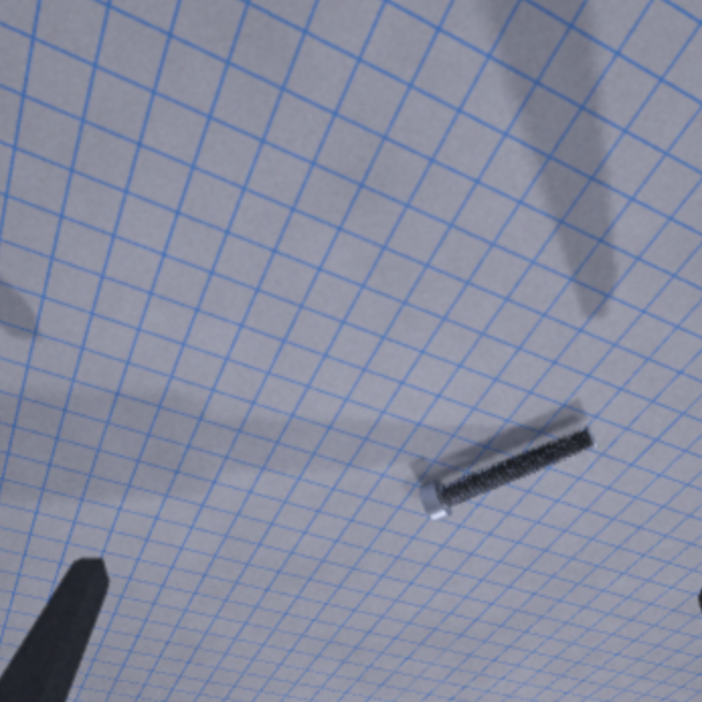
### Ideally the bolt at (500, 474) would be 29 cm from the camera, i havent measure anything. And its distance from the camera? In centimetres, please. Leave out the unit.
15

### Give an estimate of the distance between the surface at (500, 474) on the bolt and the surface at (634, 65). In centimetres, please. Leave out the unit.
8.7

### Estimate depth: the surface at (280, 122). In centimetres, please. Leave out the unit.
10.9

